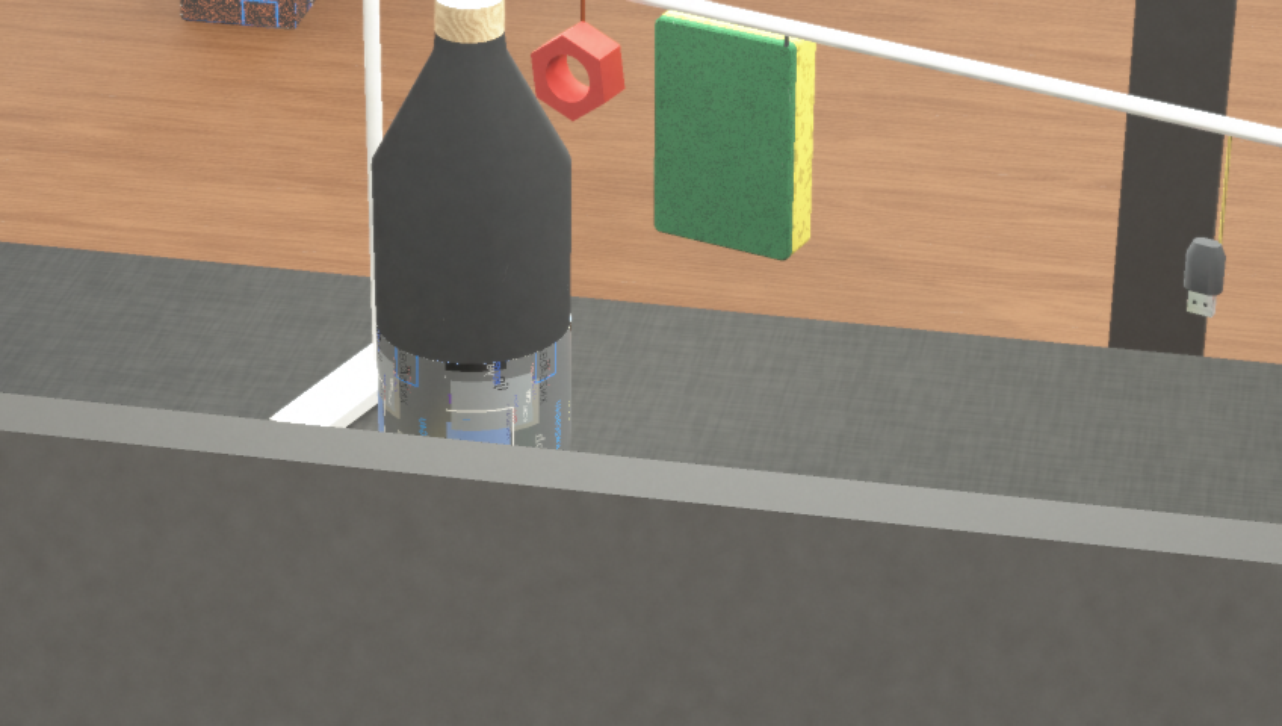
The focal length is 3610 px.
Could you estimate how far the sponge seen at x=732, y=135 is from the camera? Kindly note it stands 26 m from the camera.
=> It looks closer to 1.72 m, so I'd double-check that 26 m.
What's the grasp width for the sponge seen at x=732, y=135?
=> It measures about 0.08 m.
